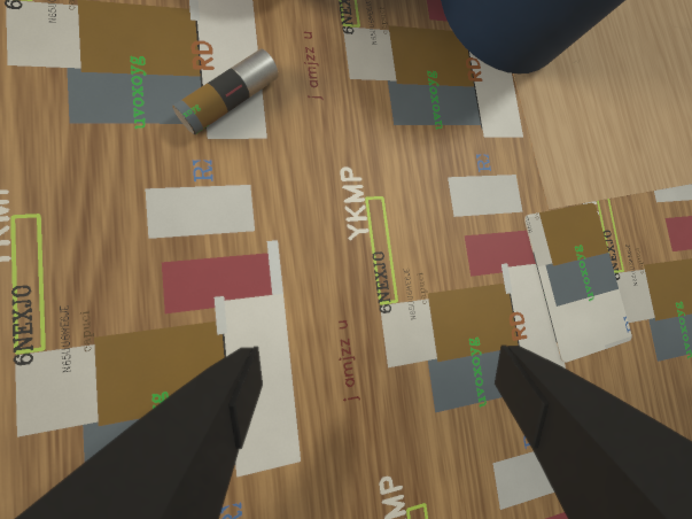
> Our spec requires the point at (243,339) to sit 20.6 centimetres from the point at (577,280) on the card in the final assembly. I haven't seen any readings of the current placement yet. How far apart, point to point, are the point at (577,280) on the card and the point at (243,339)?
about 19 centimetres
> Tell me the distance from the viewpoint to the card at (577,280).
about 20.4 centimetres
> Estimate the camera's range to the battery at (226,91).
about 15.3 centimetres
